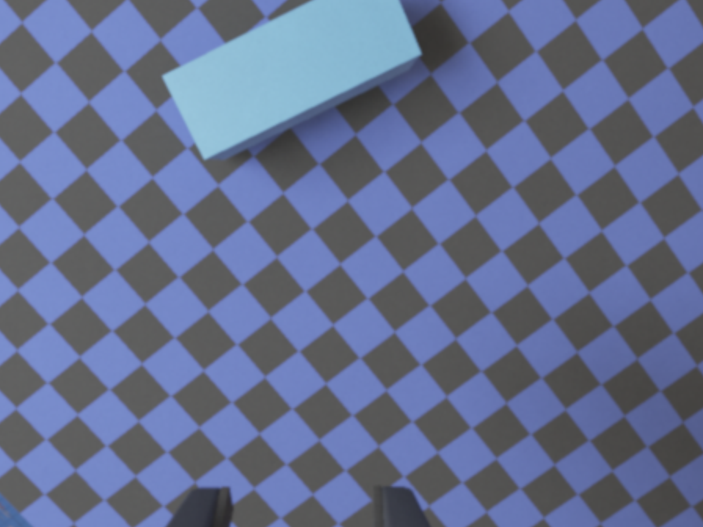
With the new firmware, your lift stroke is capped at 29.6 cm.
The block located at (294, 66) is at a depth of 20.3 cm.
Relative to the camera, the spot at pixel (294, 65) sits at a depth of 20.3 cm.
